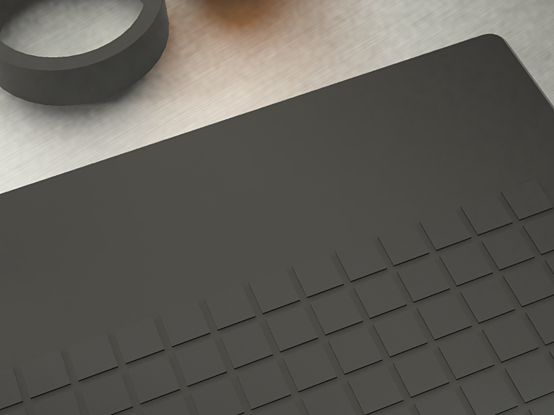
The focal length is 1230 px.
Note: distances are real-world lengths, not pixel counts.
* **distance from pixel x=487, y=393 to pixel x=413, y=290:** 5.3 cm.
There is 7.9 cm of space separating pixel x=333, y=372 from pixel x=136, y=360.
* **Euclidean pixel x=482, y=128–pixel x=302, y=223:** 9.6 cm.
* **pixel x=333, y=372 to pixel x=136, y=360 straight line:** 7.9 cm.
